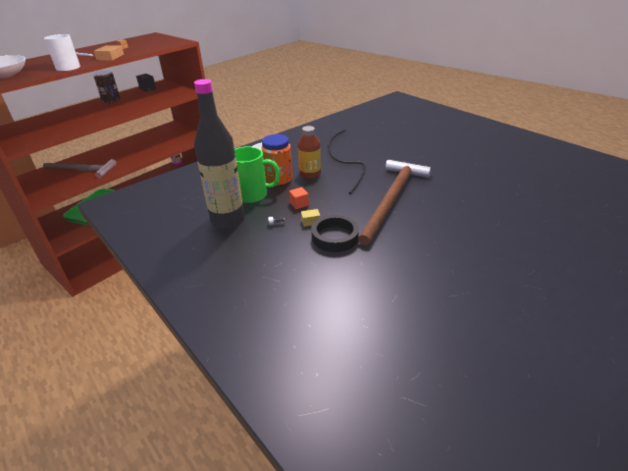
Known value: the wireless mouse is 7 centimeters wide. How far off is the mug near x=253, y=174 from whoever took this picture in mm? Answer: 964
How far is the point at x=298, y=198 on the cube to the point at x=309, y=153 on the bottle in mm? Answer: 150
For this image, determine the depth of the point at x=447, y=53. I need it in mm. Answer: 4060
